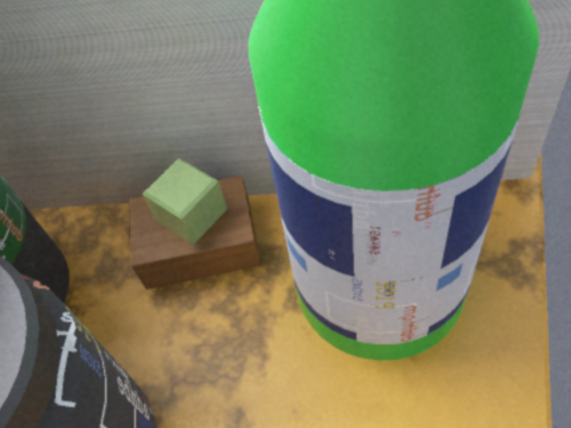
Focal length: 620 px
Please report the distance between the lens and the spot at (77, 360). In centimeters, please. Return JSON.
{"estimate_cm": 15.1}
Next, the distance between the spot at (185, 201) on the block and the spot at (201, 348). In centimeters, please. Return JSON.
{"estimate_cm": 5.6}
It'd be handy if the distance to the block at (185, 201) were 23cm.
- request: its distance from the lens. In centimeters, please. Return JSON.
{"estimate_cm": 22}
